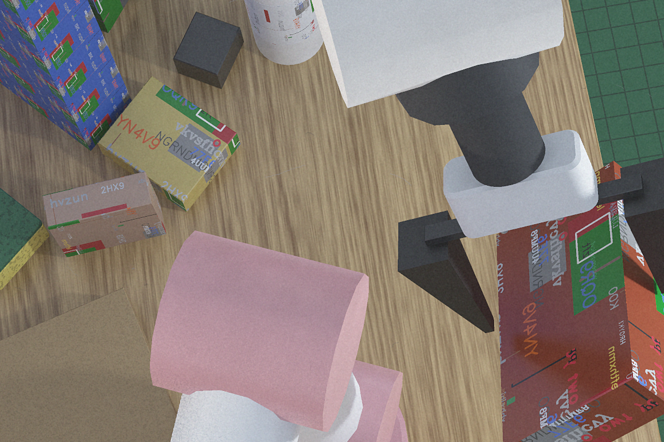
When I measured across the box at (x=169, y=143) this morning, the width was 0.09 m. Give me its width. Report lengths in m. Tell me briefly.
Edge to edge, the box at (x=169, y=143) spans 0.09 m.
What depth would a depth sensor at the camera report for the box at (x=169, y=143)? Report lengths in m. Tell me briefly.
The camera is separated from the box at (x=169, y=143) by 1.54 m.
